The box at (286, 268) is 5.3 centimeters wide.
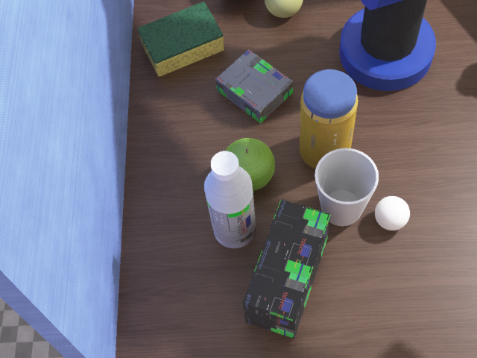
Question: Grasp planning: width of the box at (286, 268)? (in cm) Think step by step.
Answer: Physical span = 5.3 cm (from the question)
Answer: 5.3 cm
